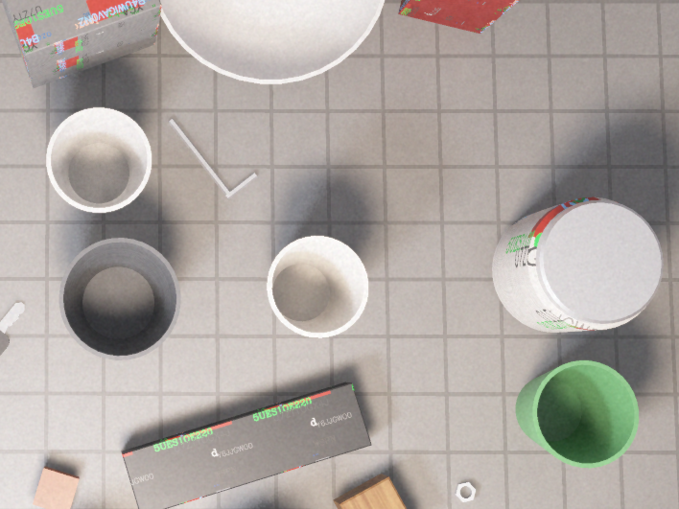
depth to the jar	1193 mm
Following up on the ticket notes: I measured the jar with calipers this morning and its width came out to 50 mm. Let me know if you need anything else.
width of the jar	50 mm
